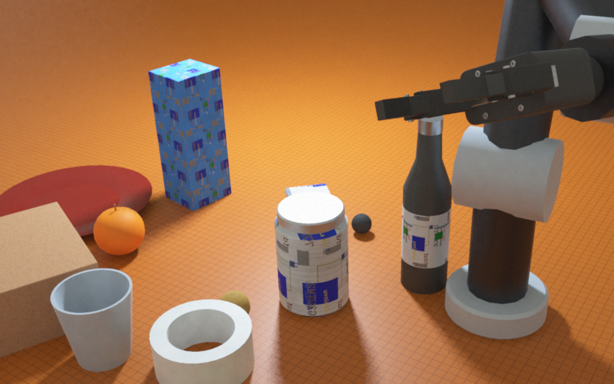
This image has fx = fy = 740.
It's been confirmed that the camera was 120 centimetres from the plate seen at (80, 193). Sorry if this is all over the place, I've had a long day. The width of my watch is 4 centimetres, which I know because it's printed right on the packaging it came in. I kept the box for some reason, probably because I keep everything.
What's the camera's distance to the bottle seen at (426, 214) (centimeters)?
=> Roughly 87 centimetres
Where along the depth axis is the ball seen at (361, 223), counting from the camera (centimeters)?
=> Roughly 104.2 centimetres
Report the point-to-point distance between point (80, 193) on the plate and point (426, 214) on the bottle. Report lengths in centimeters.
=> Roughly 60.9 centimetres
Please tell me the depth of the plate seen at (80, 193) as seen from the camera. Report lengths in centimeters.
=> 120 centimetres
